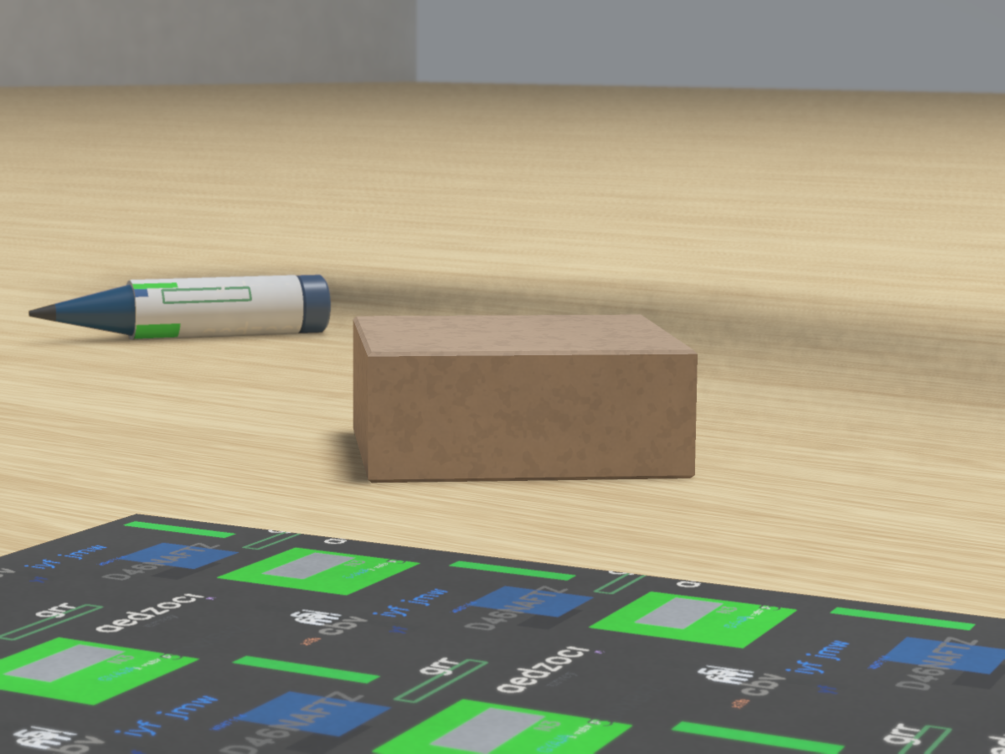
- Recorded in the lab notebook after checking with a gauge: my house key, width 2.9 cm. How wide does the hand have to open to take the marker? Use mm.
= 17
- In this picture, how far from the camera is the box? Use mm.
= 441
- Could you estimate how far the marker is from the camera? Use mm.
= 649
